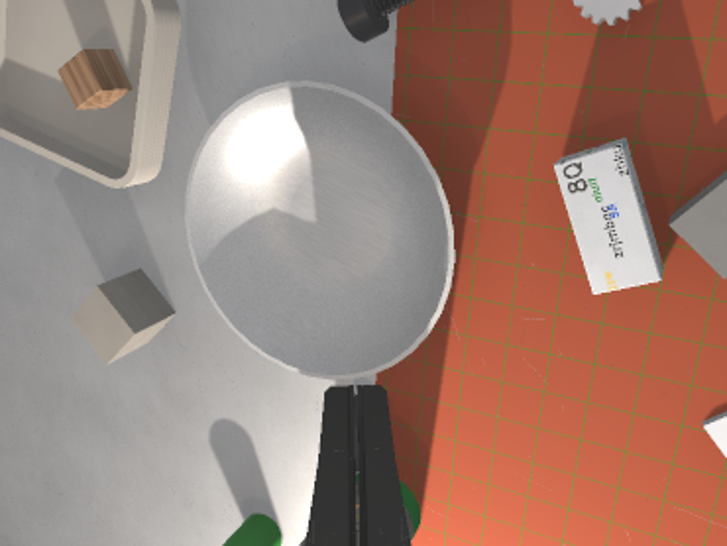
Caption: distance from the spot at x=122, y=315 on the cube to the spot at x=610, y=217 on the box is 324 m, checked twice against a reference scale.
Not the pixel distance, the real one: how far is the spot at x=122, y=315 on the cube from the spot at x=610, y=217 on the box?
About 324 millimetres, going by the photo. Is 324 m a typo?

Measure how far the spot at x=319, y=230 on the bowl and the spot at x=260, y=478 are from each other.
approx. 212 millimetres

